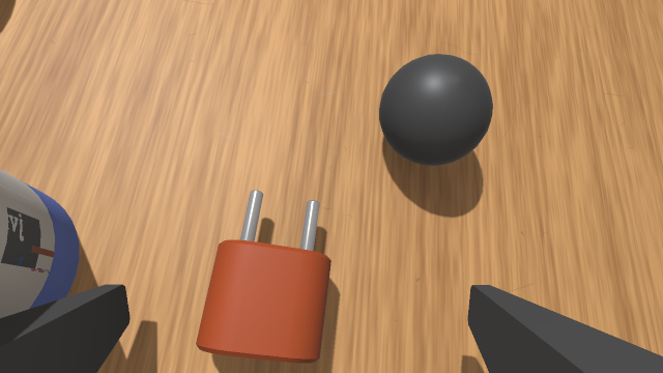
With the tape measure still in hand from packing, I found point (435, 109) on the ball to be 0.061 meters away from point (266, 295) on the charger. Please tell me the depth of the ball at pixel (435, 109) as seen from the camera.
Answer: Roughly 0.092 meters
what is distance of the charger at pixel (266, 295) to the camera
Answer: Roughly 0.079 meters
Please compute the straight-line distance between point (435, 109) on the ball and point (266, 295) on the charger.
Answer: 0.061 meters
